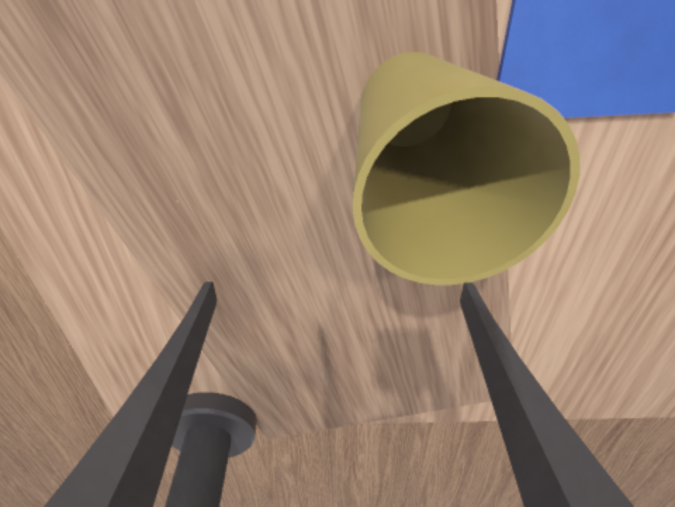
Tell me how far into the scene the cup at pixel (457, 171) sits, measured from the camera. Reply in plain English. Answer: Roughly 8 inches from the viewpoint.
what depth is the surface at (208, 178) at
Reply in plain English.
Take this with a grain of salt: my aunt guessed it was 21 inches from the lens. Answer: Its depth is about 10 inches.
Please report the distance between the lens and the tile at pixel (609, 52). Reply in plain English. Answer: The depth is 8 inches.
